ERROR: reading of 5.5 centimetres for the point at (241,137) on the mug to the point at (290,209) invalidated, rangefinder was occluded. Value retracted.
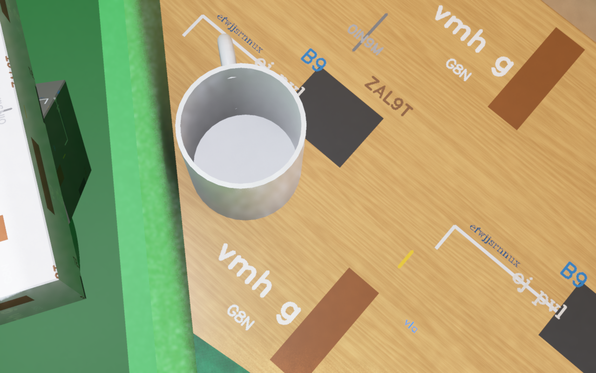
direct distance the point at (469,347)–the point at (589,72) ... 22.8 centimetres.
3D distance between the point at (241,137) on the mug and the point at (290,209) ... 6.3 centimetres.
